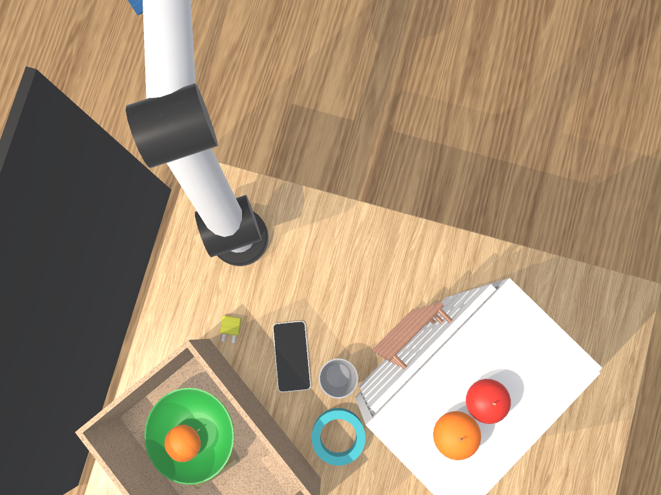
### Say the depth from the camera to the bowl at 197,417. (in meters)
~1.381 metres.

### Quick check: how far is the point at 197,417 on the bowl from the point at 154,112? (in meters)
~0.698 metres.

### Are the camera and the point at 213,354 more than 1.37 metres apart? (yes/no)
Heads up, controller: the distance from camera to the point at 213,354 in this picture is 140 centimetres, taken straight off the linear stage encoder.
Yes.

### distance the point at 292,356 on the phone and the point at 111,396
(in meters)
~0.981 metres.

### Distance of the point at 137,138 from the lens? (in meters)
~0.962 metres.

